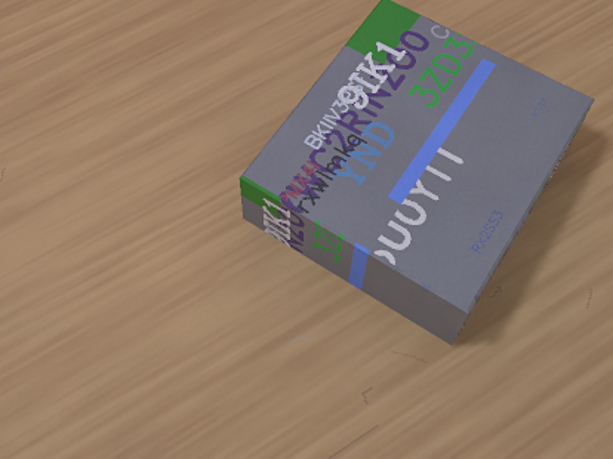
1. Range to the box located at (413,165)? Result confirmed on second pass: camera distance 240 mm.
240 mm.
